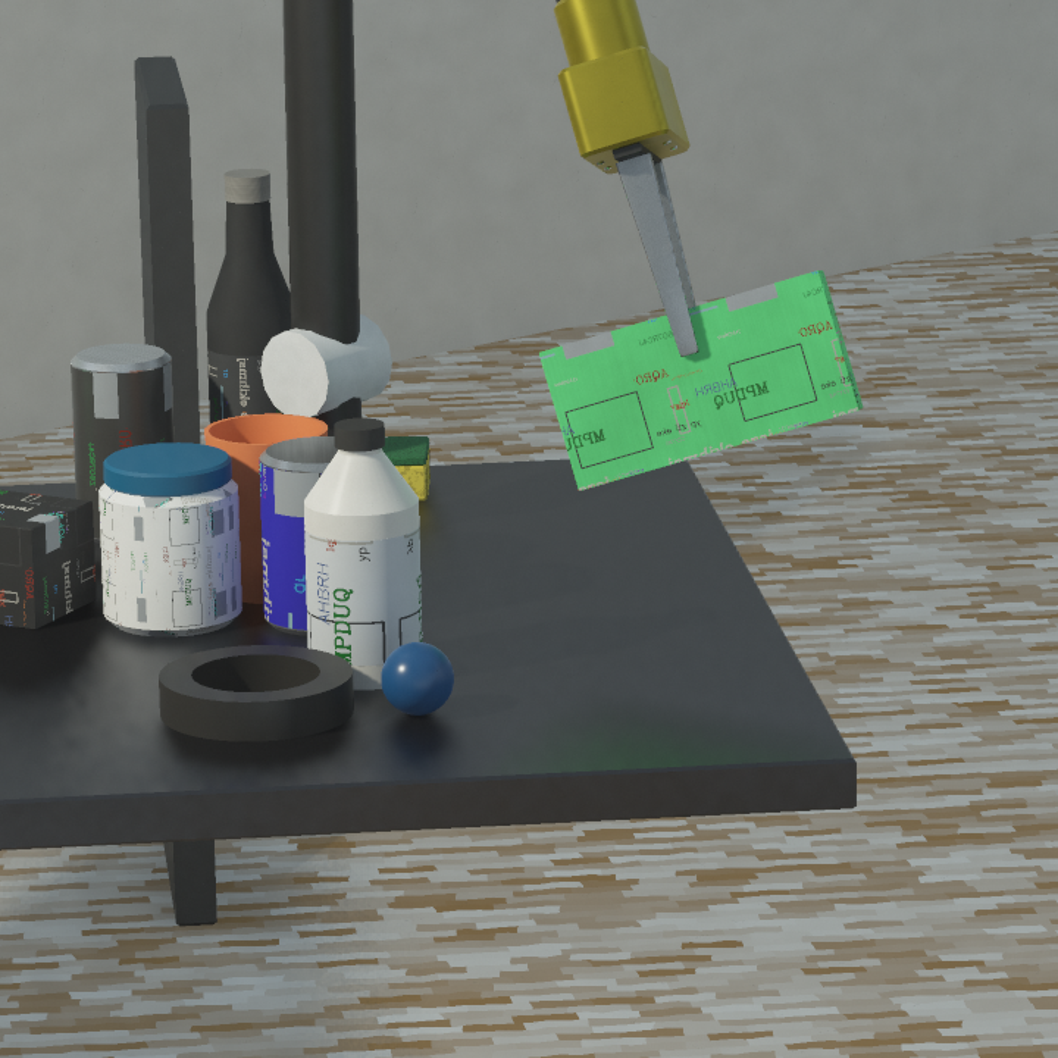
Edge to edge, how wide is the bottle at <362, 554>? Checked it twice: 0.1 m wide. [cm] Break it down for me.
Real span = 10.0 cm, as given
There's nothing to calculate: the width is 10.0 cm.
